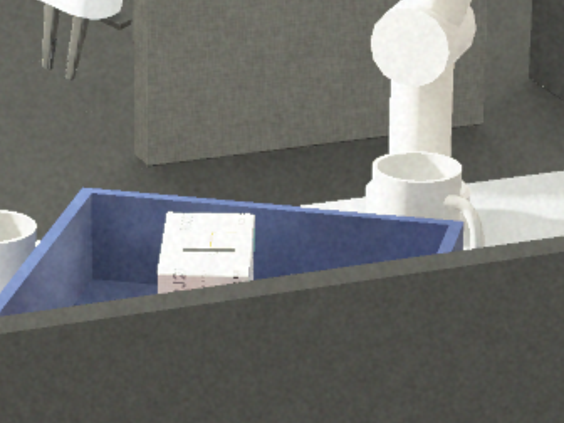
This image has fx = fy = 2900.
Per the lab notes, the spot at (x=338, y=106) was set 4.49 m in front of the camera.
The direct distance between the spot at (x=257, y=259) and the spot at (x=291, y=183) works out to 2.23 m.
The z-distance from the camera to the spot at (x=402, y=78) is 2.19 m.
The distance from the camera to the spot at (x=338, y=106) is 4.49 m.
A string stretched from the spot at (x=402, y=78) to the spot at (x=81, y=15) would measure 0.27 m.
